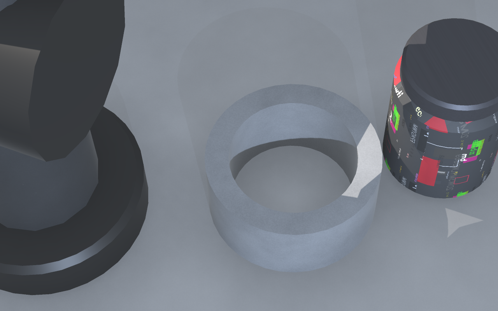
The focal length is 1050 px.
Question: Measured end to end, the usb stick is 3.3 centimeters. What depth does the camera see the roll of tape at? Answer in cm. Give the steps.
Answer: Physical size ≈ 10.1 cm
Endpoints: (207, 185), (381, 170)
Apparent size = √((381 - 207)² + (185 - 170)²) = 175 px
Depth = focal length · physical size / apparent size = 1050 · 10.1 / 175 = 60.6 cm
